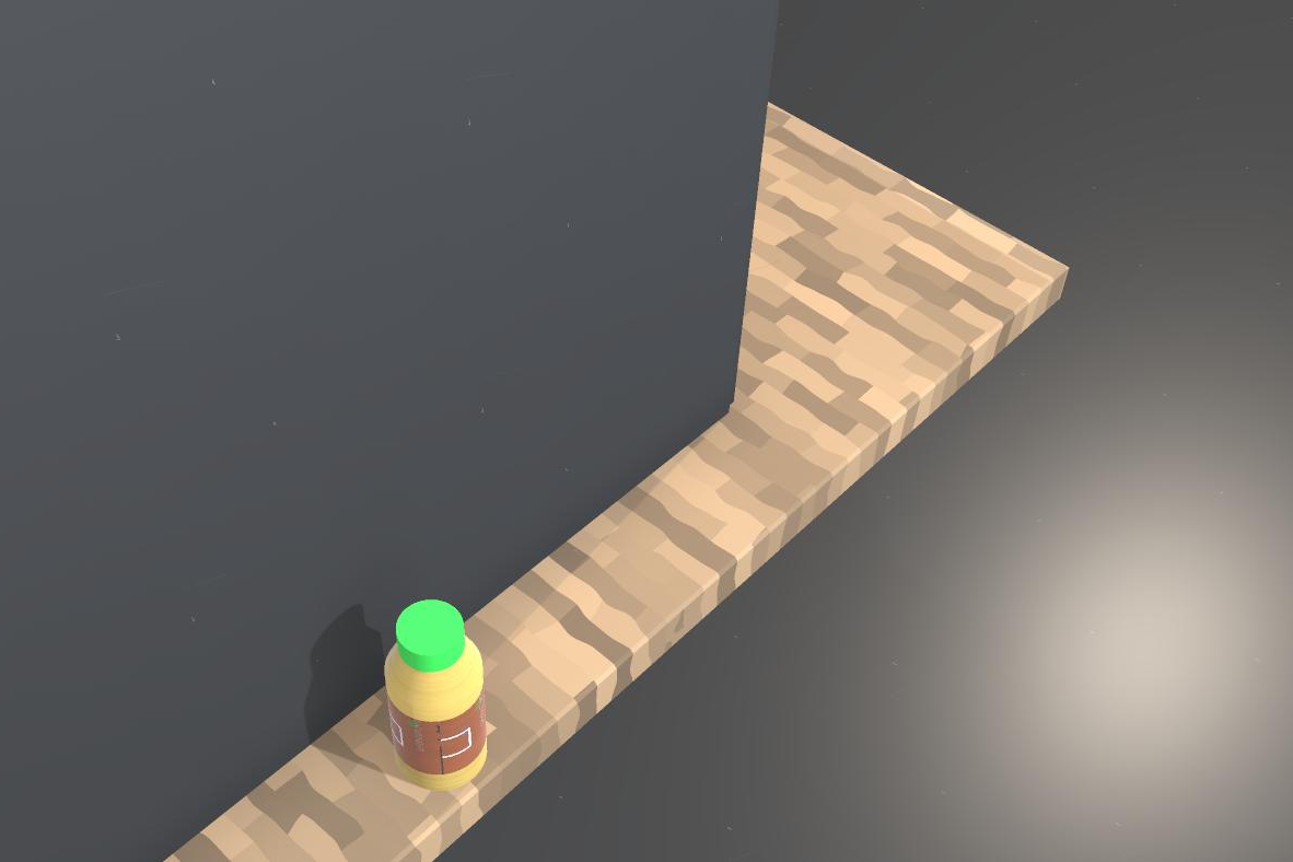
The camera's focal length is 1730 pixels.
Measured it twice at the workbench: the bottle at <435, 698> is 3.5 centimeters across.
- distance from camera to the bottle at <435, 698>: 62.3 centimeters.
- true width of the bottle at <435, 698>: 3.5 centimeters.
